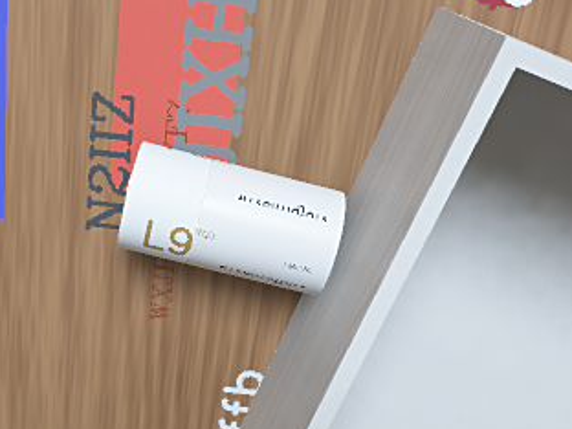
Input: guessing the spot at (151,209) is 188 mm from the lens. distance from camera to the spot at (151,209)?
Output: The depth is 190 mm.
